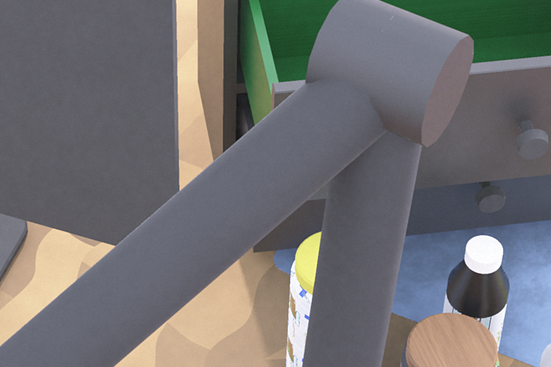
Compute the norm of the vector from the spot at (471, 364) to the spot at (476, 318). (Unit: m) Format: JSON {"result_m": 0.07}
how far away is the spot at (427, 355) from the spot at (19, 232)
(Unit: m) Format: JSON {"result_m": 0.42}
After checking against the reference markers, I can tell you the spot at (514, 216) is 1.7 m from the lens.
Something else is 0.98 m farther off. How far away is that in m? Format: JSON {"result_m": 2.68}
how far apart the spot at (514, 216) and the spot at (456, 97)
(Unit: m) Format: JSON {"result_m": 0.63}
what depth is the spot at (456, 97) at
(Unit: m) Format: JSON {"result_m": 1.09}
